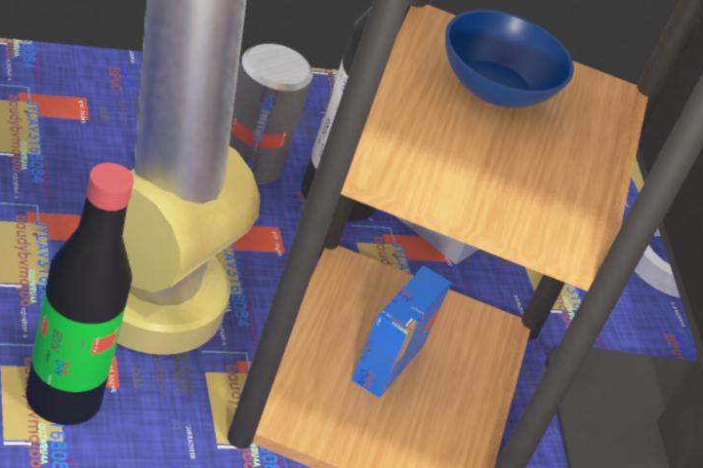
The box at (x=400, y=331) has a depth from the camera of 121.6 cm.
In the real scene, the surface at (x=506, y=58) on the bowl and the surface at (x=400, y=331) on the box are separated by 22.9 cm, point to point.
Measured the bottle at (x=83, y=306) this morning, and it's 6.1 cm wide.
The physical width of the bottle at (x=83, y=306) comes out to 6.1 cm.
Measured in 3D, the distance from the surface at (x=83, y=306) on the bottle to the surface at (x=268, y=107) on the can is 36.5 cm.
